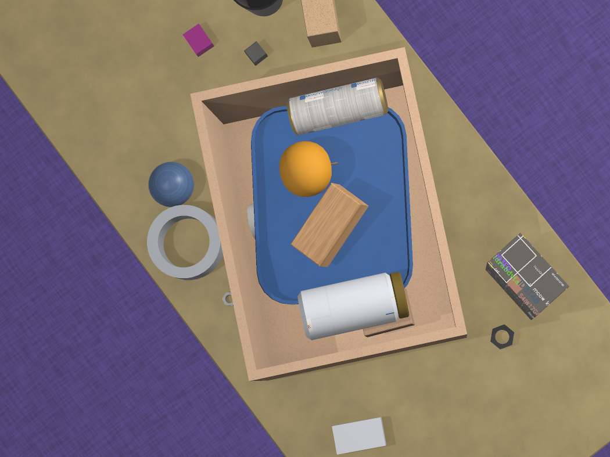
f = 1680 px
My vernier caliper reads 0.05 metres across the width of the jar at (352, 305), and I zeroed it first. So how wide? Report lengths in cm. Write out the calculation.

Actual span = 5.0 cm (given)
There's nothing to calculate: the width is 5.0 cm.
